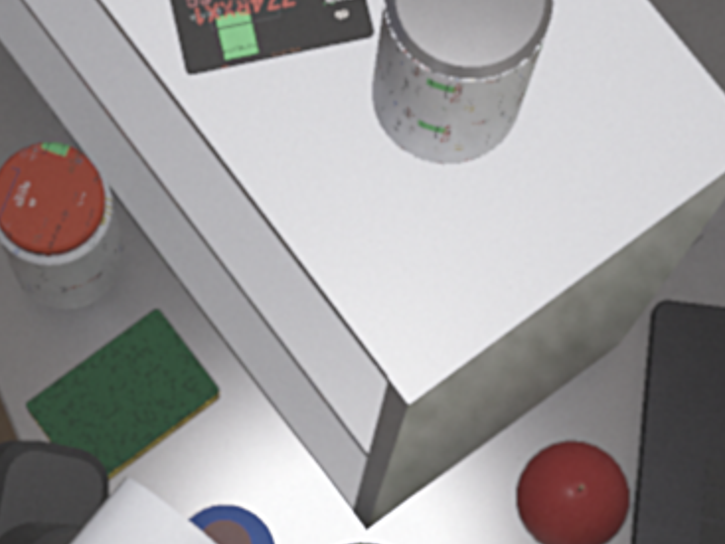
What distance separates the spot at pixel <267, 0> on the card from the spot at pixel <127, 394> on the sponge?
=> 41.7 cm
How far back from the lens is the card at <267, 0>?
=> 101.5 cm
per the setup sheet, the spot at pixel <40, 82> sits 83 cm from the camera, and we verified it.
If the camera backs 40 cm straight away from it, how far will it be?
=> 123 cm
